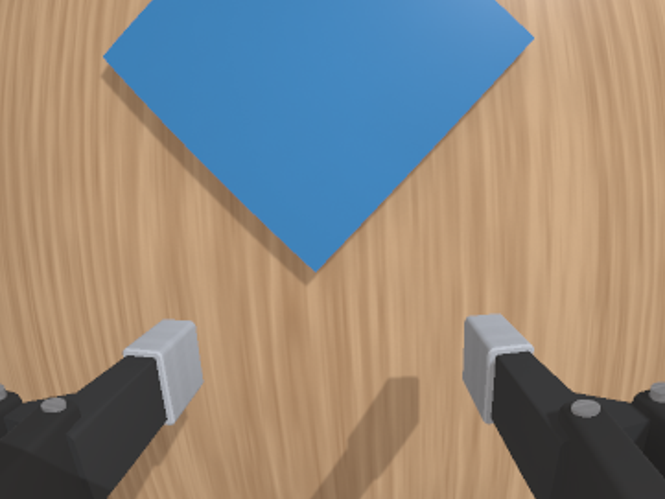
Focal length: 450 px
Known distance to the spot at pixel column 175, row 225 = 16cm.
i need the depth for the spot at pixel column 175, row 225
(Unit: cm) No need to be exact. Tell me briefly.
According to the information above, 16cm.
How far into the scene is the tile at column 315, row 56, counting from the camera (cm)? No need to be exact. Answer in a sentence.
The depth is 14cm.
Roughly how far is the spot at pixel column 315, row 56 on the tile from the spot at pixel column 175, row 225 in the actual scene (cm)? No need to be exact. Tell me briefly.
Straight line: 8cm.
